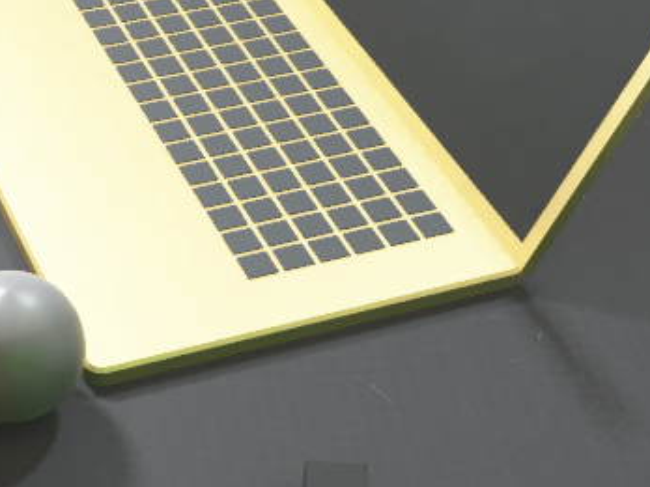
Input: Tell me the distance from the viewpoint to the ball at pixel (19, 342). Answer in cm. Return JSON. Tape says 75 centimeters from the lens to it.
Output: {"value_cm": 75}
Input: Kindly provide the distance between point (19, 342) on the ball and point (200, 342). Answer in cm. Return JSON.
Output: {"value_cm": 10.5}
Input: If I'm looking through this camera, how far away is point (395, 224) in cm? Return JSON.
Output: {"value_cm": 90.4}
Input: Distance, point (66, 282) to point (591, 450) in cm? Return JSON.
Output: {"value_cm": 25.3}
